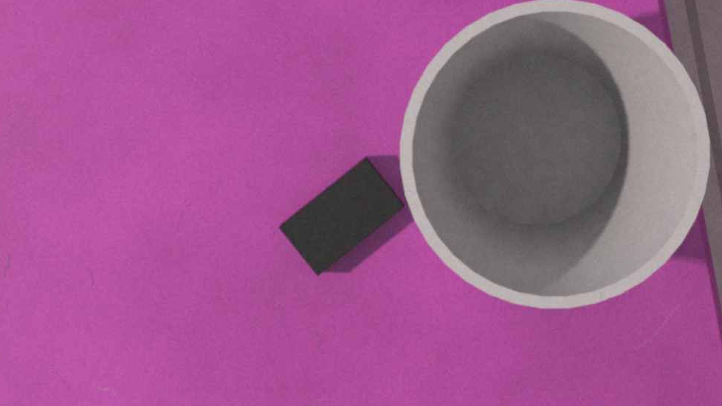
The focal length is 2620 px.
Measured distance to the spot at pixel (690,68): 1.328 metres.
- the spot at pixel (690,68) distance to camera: 1.328 metres
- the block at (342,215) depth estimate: 0.701 metres
